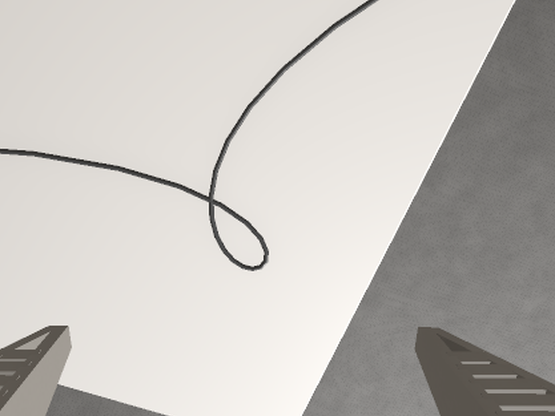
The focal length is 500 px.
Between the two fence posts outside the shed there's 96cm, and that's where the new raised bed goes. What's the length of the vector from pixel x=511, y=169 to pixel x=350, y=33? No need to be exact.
About 87cm, straight-line.

